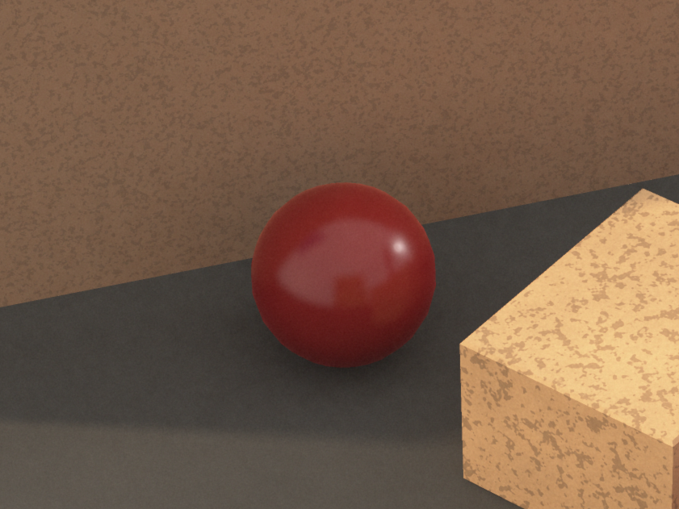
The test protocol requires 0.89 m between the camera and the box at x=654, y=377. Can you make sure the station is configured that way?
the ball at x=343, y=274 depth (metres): 0.798
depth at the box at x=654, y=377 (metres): 0.757
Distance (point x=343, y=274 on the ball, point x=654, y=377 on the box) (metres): 0.081
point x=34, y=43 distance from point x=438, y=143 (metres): 0.107
